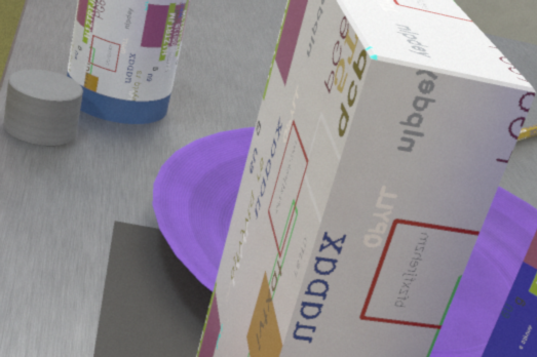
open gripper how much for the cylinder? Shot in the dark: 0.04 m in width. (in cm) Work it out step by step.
Distance from the camera ≈ 50.6 cm
Endpoints: (7, 102), (80, 113)
Apparent span = √((80 - 7)² + (113 - 102)²) = 74 px
Focal length ≈ 960 px
Physical span = distance from the camera × apparent span / focal length = 50.6 × 74 / 960 = 3.9 cm
